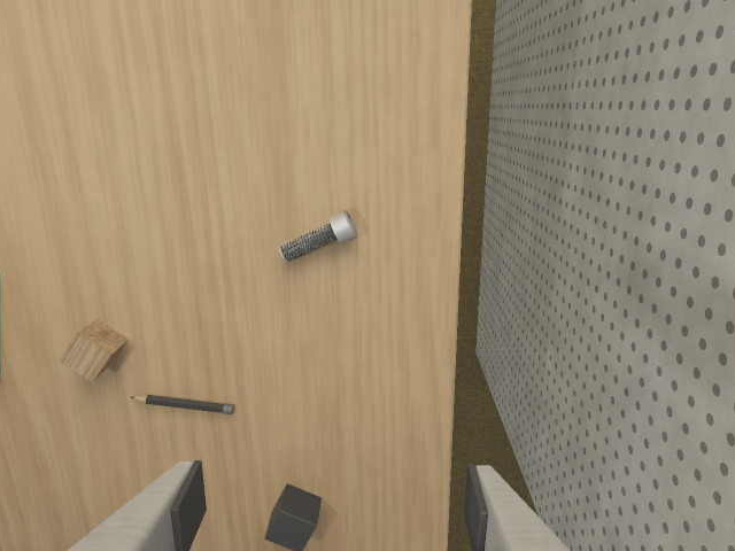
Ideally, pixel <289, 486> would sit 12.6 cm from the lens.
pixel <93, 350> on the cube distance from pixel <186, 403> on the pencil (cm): 9.3
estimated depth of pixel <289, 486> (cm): 51.2
